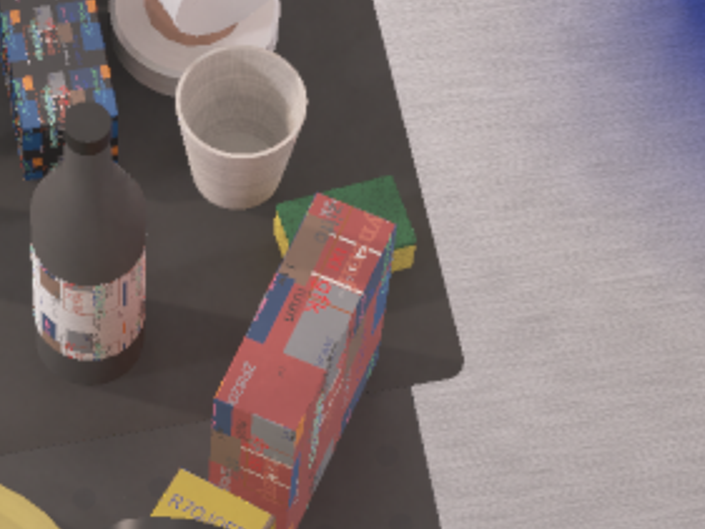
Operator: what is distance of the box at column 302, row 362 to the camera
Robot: About 2.35 m
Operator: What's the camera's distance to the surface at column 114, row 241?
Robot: About 2.39 m
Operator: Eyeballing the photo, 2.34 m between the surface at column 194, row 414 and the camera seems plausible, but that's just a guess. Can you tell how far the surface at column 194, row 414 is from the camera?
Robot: About 2.55 m
